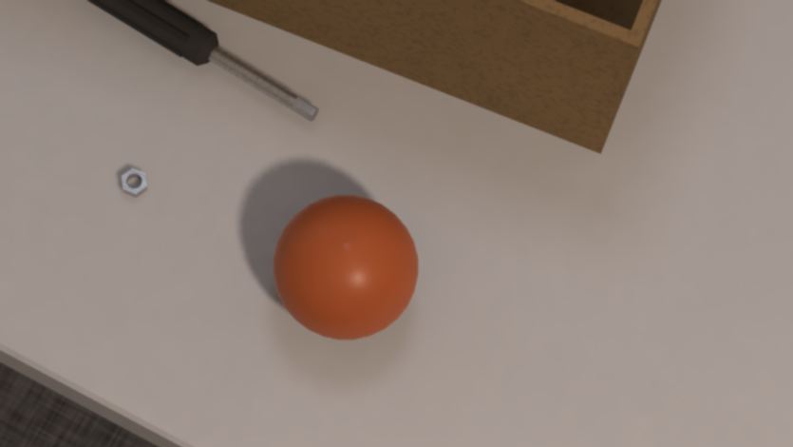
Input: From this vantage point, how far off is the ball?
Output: Somewhere near 95.4 centimetres.
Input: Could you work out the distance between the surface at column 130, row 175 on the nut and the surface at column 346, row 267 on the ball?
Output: I get 11.4 centimetres.
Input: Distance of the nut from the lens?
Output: The nut sits about 101.3 centimetres away.
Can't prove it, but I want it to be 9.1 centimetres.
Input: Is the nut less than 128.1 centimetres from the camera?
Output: yes
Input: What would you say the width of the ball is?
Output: That'd be about 5.5 centimetres.
